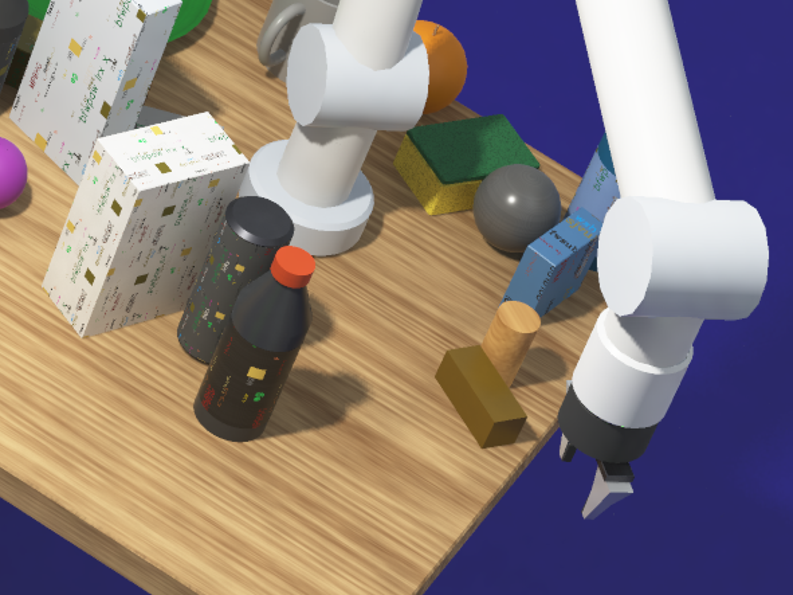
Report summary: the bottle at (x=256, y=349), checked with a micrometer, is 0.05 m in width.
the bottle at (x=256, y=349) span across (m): 0.05
